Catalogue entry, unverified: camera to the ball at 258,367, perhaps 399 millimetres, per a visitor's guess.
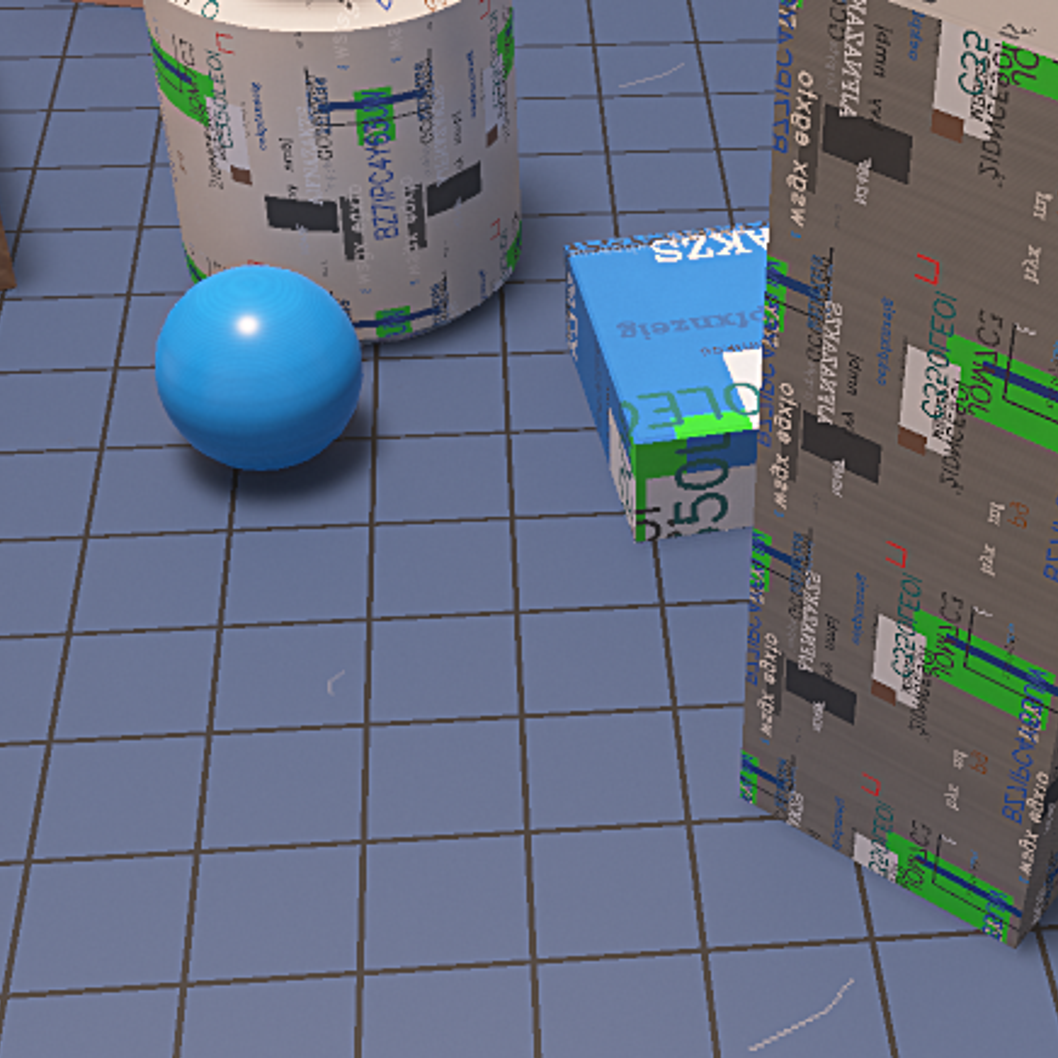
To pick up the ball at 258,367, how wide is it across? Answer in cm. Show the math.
Distance ≈ 43.8 cm
Endpoints: (185, 294), (331, 440)
Size in the image = sqrt((331 - 185)^2 + (440 - 294)^2) = 206 px
Focal length ≈ 2140 px
Actual size = distance * size in the image / focal length = 43.8 * 206 / 2140 = 4.2 cm
